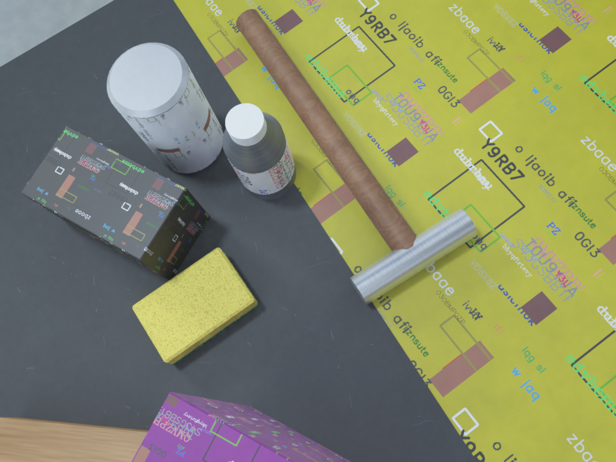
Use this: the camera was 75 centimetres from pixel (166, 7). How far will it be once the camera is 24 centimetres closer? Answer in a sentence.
It works out to 51 centimetres.

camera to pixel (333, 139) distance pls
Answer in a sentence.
The camera sees pixel (333, 139) at a depth of 65 centimetres.

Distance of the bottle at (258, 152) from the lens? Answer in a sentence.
The camera is separated from the bottle at (258, 152) by 58 centimetres.

